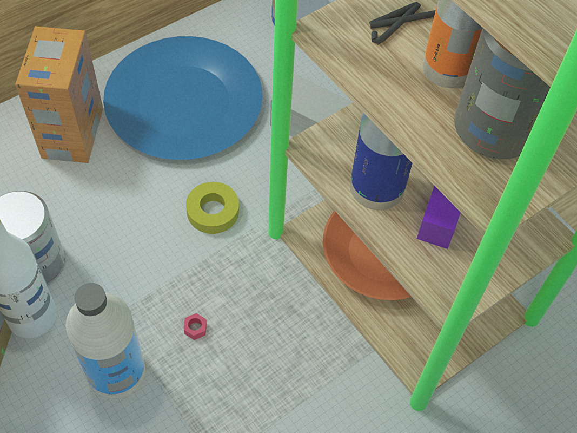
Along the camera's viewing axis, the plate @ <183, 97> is 1214 millimetres out.
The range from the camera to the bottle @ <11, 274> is 898 millimetres.
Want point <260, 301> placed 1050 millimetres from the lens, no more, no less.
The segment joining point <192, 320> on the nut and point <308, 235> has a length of 184 millimetres.
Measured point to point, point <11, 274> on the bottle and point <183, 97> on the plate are 414 millimetres apart.
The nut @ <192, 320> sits 1031 millimetres from the camera.
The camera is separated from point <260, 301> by 1056 millimetres.
